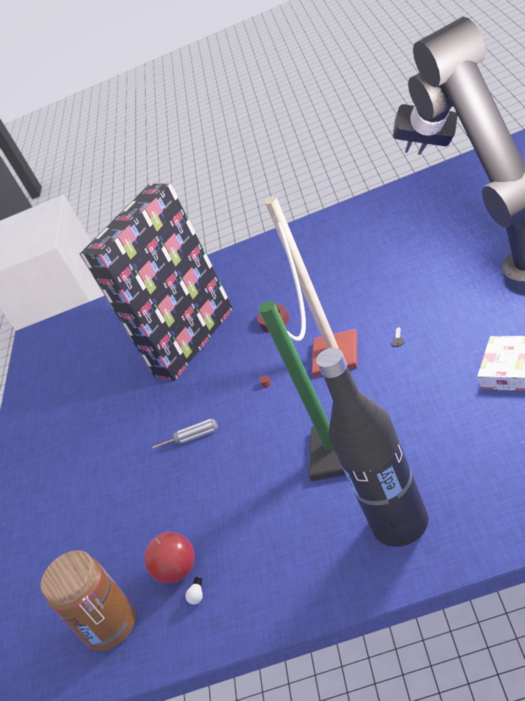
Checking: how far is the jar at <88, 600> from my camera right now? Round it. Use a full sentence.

In camera coordinates, the jar at <88, 600> has a depth of 42 inches.

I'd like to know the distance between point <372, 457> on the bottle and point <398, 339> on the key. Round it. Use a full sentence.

As the crow flies, point <372, 457> on the bottle to point <398, 339> on the key is 17 inches.

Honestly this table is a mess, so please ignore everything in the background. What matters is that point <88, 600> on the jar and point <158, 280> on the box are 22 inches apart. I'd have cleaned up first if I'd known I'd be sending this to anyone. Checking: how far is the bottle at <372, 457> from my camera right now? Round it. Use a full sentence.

The range from the camera to the bottle at <372, 457> is 37 inches.

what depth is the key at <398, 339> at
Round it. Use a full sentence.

The z-distance from the camera to the key at <398, 339> is 52 inches.

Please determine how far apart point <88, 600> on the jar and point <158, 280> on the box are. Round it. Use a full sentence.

A string stretched from point <88, 600> on the jar to point <158, 280> on the box would measure 22 inches.

